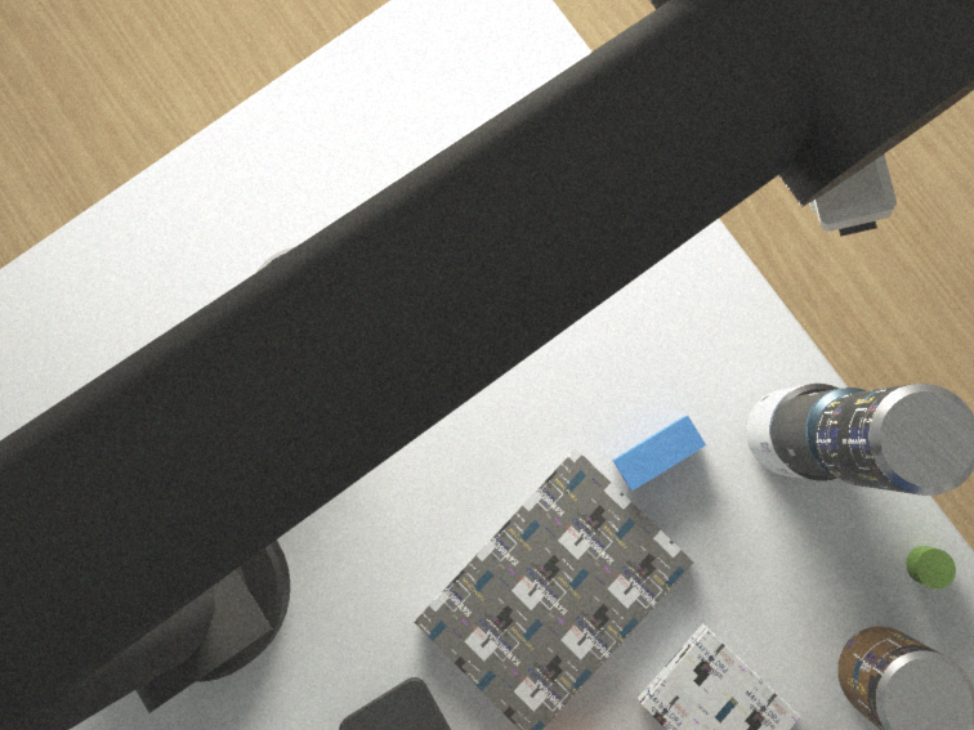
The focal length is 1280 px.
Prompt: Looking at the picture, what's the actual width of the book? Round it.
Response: 12cm

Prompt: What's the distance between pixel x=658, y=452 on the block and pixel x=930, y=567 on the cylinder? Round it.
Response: 21cm

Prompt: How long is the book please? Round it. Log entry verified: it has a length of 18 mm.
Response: About 18cm, going by the photo. Is 18 mm a typo?

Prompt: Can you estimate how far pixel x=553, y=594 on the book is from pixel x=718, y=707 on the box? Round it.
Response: 14cm

